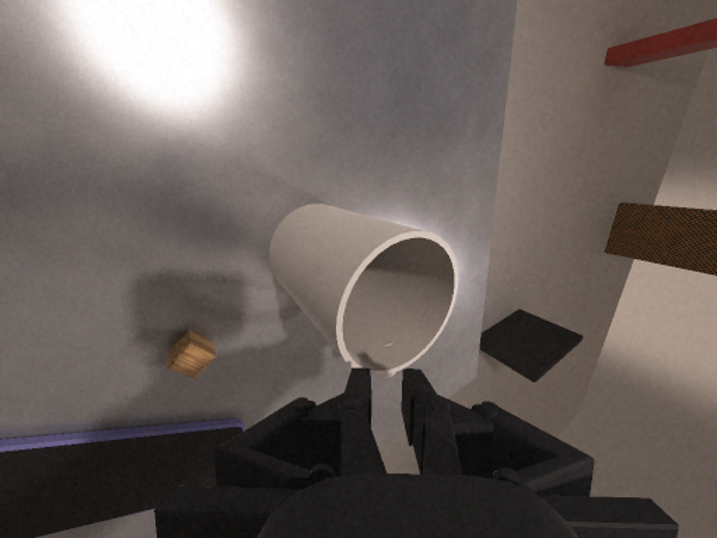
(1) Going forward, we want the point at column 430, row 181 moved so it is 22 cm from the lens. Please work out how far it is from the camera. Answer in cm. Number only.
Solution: 25.6
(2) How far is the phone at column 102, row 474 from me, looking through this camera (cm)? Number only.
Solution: 17.3
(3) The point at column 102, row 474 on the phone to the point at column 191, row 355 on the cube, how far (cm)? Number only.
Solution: 9.9
